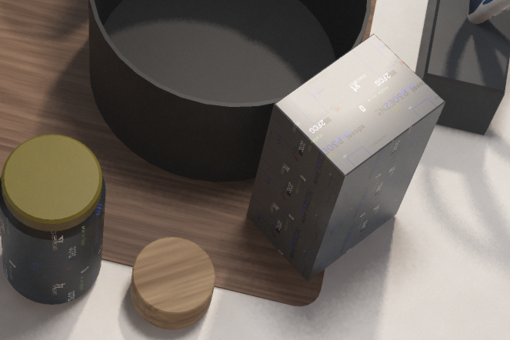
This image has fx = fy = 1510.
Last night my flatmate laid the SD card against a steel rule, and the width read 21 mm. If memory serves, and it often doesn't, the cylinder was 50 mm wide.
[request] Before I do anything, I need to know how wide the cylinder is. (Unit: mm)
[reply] It's about 56 mm across.
